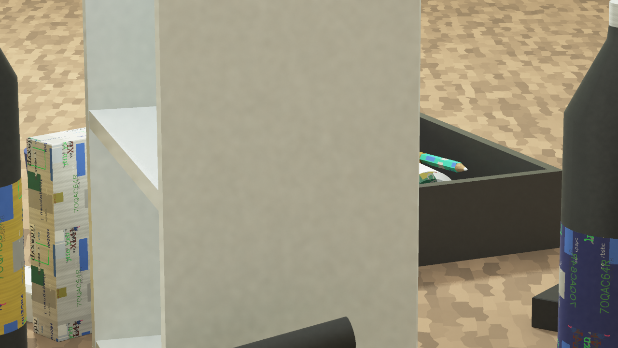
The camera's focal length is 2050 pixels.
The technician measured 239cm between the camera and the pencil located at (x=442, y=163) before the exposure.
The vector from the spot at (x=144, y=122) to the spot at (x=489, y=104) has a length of 130cm.
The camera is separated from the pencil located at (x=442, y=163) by 239cm.
